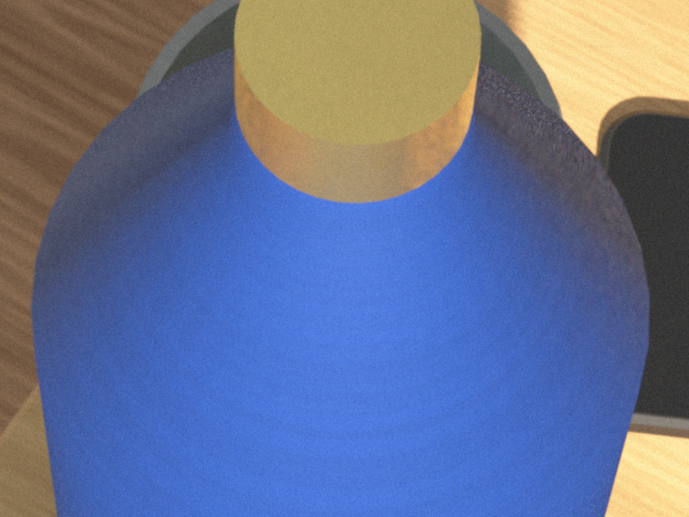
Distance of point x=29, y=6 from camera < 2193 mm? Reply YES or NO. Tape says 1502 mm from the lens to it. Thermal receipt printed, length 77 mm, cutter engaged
YES

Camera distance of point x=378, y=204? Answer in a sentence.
The depth is 424 mm.

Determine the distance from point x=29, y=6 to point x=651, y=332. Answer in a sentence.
I get 808 mm.

